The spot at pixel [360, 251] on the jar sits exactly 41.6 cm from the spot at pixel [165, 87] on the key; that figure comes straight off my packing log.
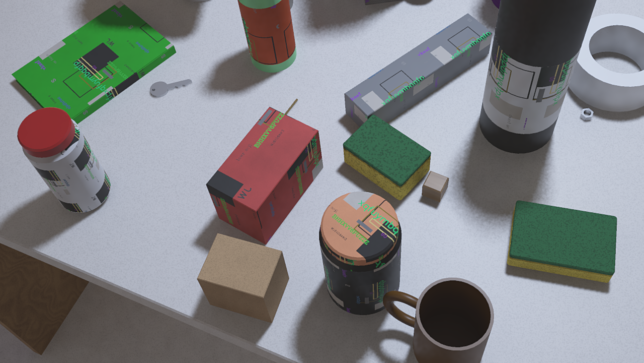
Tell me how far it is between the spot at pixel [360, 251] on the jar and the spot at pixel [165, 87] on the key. 41.6 cm
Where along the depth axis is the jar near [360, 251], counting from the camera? 67.8 cm
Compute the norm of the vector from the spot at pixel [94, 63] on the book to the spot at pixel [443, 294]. 55.4 cm
